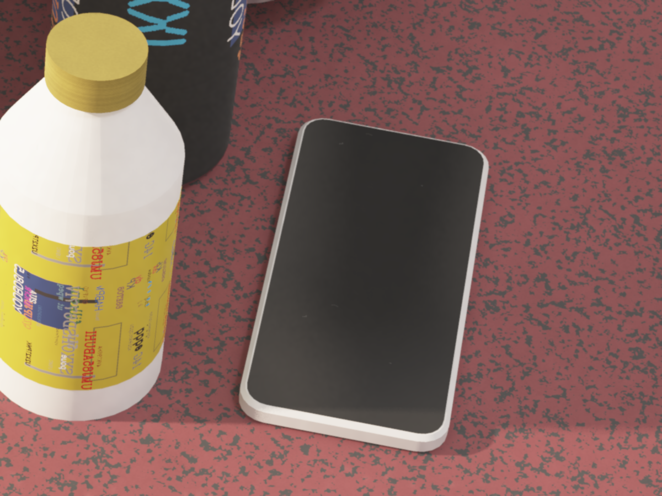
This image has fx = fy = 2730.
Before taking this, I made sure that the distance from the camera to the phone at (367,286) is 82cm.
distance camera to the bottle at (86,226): 72.3cm
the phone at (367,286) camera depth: 82cm
